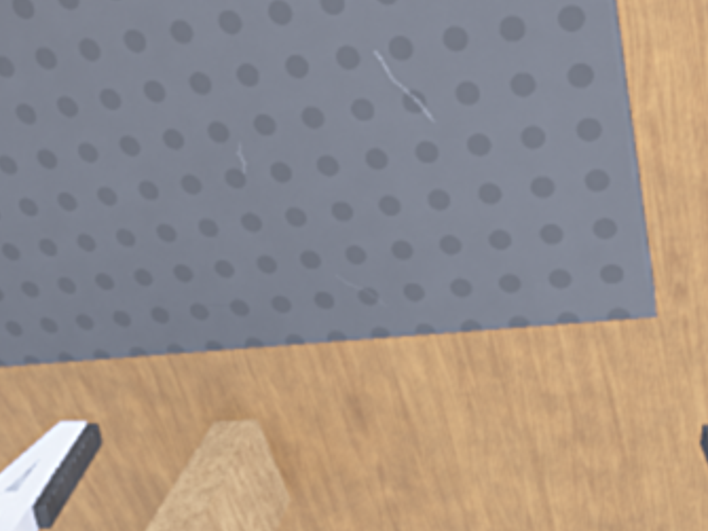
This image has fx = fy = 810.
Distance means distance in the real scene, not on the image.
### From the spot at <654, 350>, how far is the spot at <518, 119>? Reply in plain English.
roughly 1.217 meters

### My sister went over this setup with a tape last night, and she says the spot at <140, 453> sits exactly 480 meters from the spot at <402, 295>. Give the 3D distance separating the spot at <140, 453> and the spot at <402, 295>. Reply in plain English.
That 480 meters doesn't fit this picture. I'd estimate 1.692 meters.

